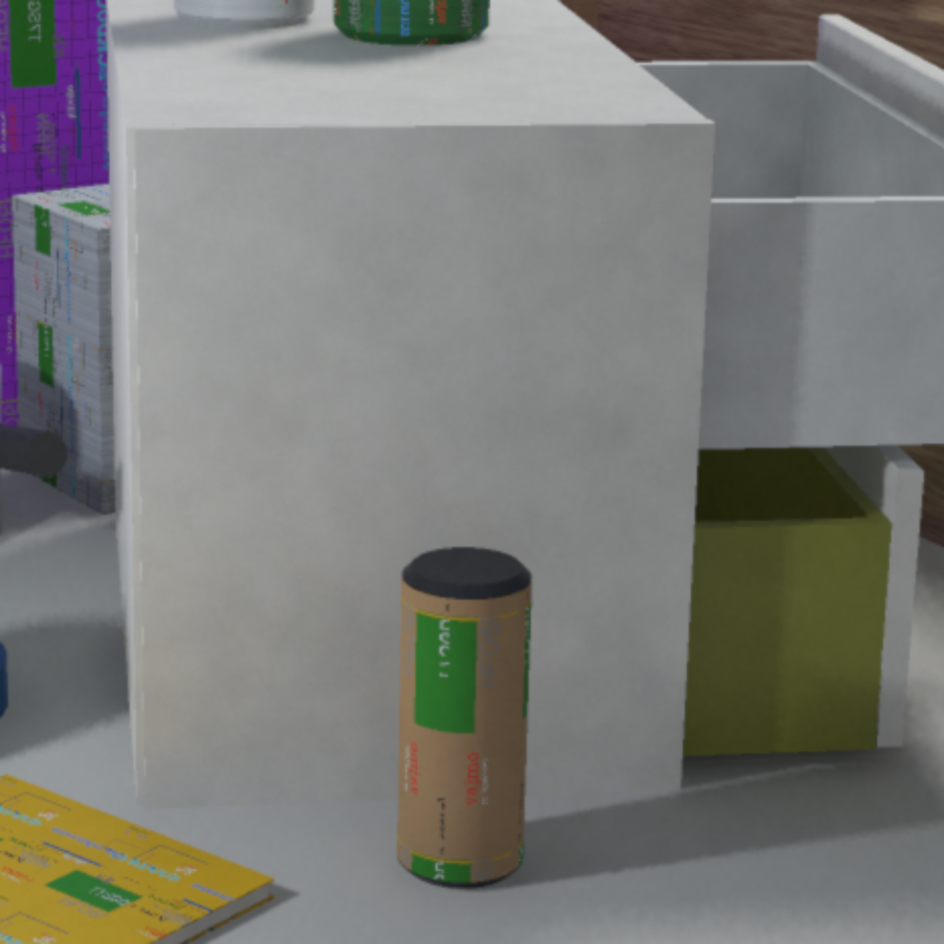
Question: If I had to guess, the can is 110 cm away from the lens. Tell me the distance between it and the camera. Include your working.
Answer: Actual span ≈ 14.0 cm
Edge pixels: (460, 888), (467, 548)
Span in the image = √((467 − 460)² + (888 − 548)²) = 340 px
Focal length ≈ 2700 px
Distance from the camera = focal length × actual span ÷ span in the image = 2700 × 14.0 ÷ 340 = 111.2 cm
